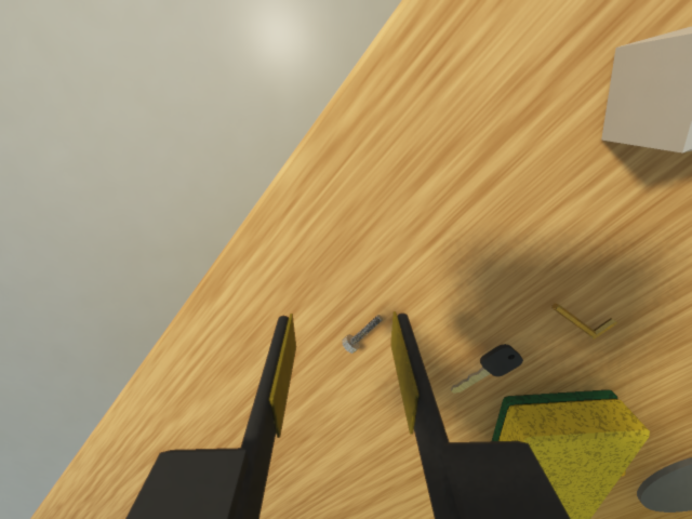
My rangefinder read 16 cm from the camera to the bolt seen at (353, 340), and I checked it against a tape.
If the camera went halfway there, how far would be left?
8 cm.

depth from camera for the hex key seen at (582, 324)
About 16 cm.

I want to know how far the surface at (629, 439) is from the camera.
About 16.8 cm.

